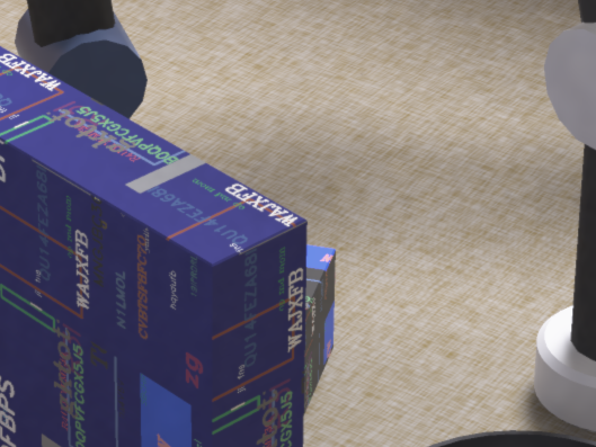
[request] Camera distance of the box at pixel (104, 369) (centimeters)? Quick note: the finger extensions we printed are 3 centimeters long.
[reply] 140 centimeters
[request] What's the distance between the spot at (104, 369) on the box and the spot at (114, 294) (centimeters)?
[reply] 4 centimeters
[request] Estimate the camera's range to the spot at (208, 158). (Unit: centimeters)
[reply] 191 centimeters
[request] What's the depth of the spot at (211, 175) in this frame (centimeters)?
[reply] 137 centimeters
